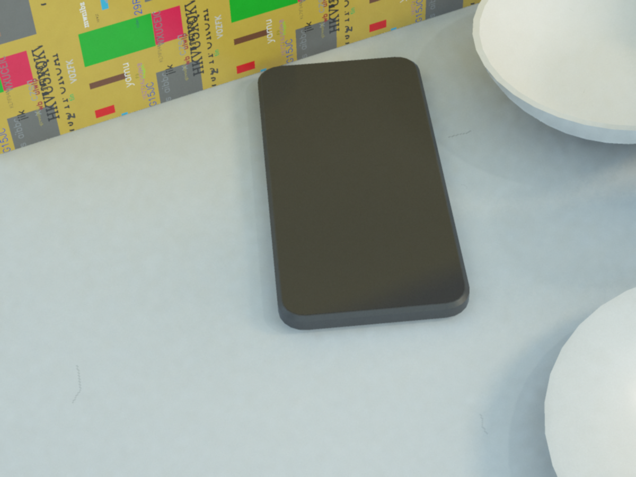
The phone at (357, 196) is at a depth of 21 inches.
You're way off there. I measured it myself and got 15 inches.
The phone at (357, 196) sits 15 inches from the camera.
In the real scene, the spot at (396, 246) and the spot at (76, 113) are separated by 5 inches, point to point.
